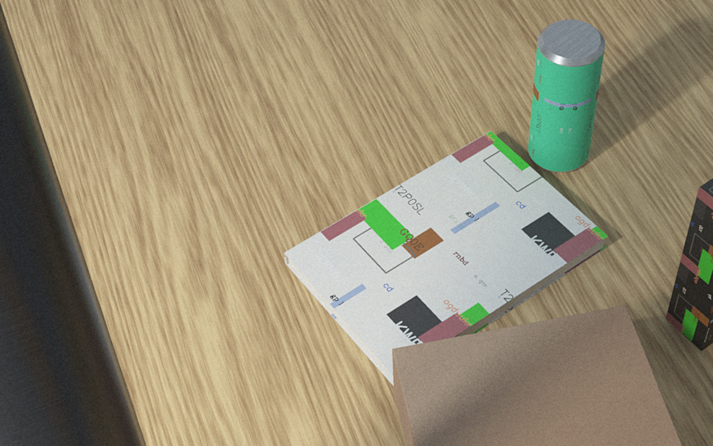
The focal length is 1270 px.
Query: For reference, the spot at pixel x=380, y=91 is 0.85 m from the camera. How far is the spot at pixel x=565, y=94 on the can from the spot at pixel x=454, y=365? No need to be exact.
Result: A straight line from the spot at pixel x=565, y=94 on the can to the spot at pixel x=454, y=365 would be 0.18 m long.
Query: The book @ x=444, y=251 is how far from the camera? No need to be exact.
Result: In camera coordinates, the book @ x=444, y=251 has a depth of 0.75 m.
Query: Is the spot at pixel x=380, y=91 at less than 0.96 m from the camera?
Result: yep
